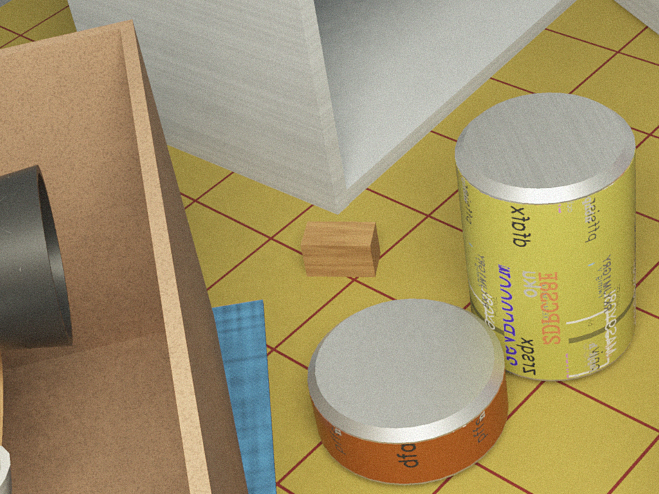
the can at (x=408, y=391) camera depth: 57.5 cm
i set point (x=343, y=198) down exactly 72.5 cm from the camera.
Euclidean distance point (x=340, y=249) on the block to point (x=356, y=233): 1.2 cm
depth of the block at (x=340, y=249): 67.6 cm
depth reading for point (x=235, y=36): 69.2 cm
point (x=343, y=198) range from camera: 72.5 cm
